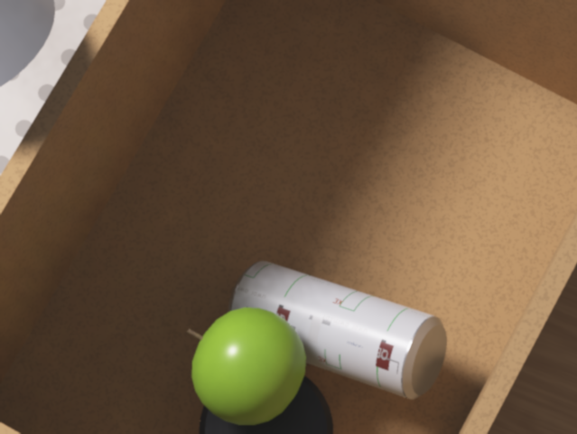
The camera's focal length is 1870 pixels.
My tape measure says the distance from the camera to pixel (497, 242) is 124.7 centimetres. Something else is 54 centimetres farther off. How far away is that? 178.7 centimetres
